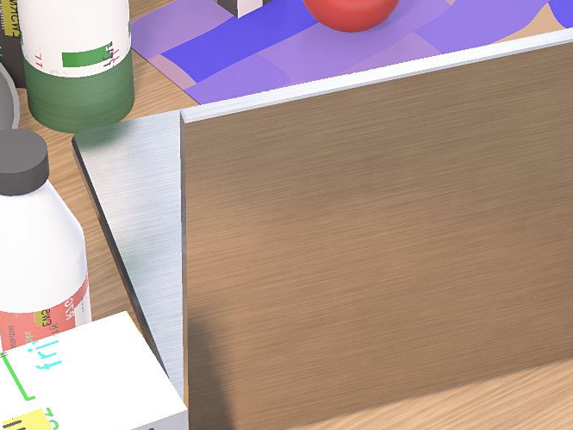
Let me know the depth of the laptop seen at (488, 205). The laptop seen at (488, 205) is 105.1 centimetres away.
It's 105.1 centimetres away.

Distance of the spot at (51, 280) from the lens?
The depth is 103.4 centimetres.

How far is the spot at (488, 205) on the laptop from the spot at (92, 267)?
25.5 centimetres

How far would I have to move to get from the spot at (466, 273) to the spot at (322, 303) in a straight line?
Straight line: 7 centimetres.

